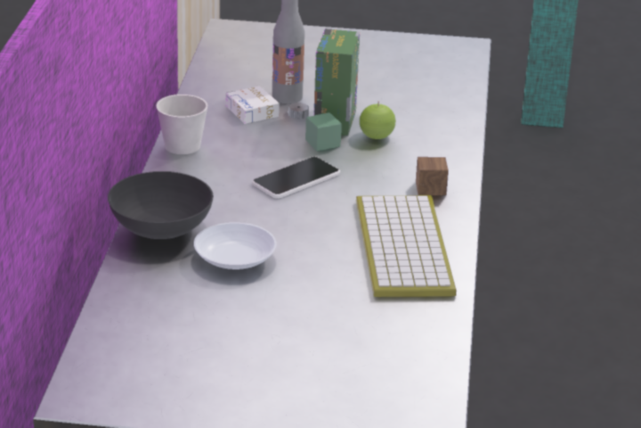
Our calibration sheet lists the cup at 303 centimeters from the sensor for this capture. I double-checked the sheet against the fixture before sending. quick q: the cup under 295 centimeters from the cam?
no
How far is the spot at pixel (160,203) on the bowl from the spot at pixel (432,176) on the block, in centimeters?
roughly 49 centimeters
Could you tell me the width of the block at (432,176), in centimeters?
roughly 6 centimeters
